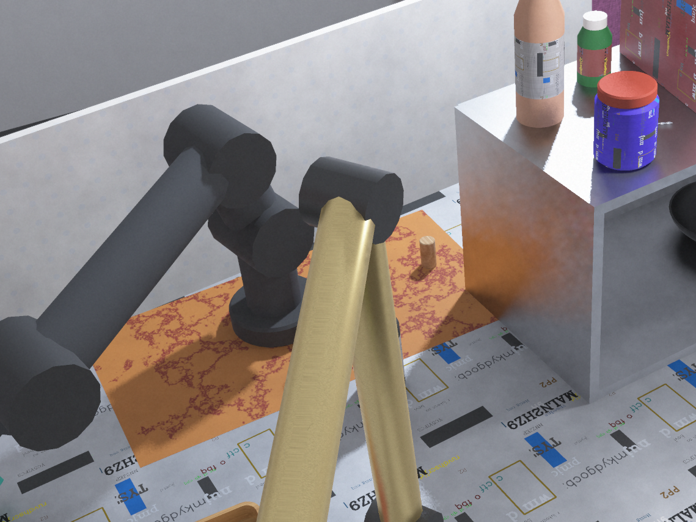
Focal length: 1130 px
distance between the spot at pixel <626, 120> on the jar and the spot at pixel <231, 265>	3.4 ft
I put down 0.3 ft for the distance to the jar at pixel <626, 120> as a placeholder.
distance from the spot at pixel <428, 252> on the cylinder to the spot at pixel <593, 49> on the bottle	1.3 ft
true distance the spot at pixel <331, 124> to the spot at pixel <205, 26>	7.5 ft
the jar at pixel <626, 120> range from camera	4.1 ft
